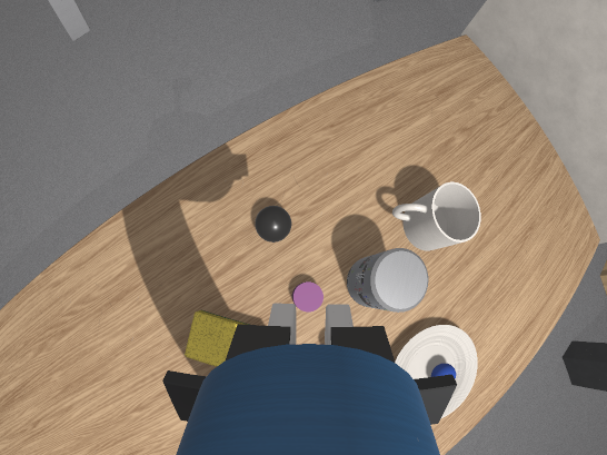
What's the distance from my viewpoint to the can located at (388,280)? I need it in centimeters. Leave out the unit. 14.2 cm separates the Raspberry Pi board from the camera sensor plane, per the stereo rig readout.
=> 32.2
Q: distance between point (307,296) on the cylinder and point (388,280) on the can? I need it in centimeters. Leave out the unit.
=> 11.9
